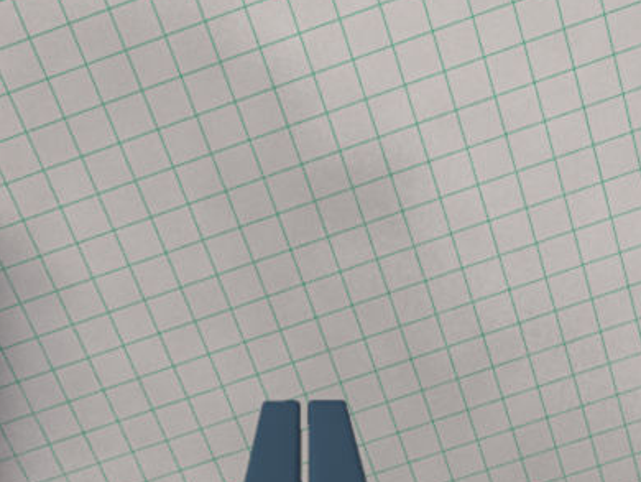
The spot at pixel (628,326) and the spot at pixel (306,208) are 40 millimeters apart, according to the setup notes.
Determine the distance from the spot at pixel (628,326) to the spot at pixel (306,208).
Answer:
40 millimeters
